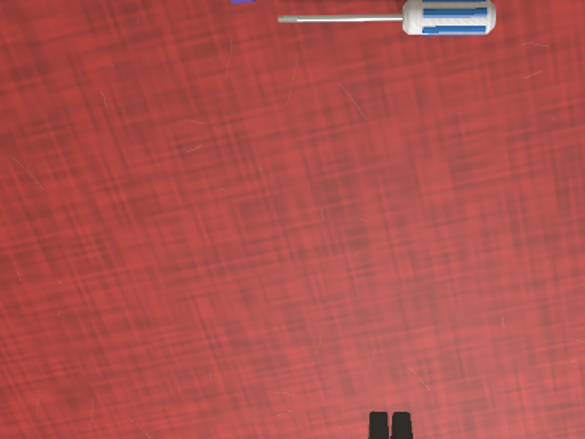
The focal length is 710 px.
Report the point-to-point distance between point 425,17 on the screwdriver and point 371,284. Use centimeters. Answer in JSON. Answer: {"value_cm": 17.1}
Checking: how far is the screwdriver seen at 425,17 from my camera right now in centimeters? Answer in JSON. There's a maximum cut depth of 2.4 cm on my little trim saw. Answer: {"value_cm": 35.2}
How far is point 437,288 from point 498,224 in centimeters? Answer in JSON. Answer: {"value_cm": 5.7}
